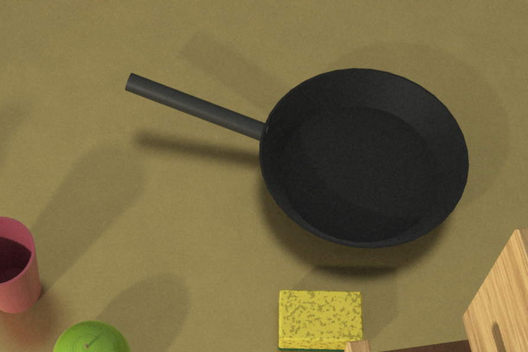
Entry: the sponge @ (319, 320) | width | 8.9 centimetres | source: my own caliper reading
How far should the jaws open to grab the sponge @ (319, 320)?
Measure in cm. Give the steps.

Physical size = 8.9 cm, as given
There's nothing to calculate: the width is 8.9 cm.
